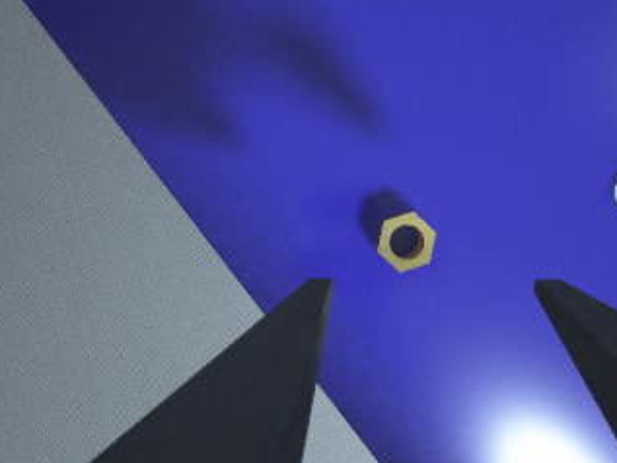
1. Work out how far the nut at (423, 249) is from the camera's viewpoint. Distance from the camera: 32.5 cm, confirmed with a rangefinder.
32.5 cm
